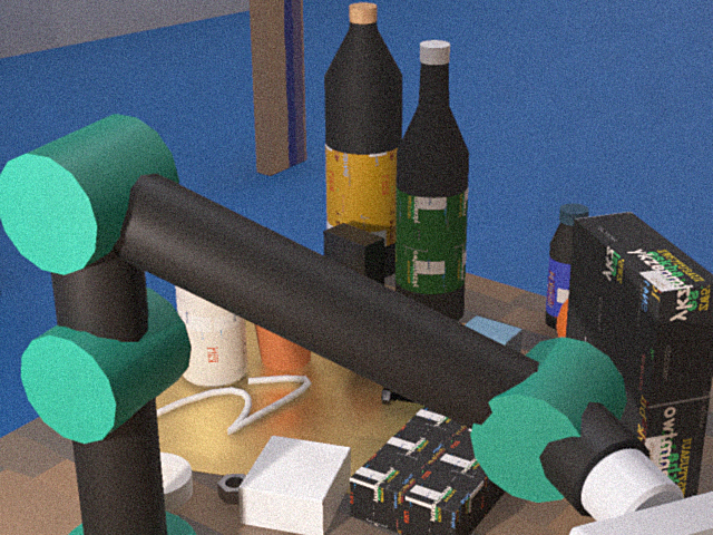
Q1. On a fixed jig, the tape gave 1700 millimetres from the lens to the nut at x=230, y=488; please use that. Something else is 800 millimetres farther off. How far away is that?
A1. It works out to 2500 millimetres.

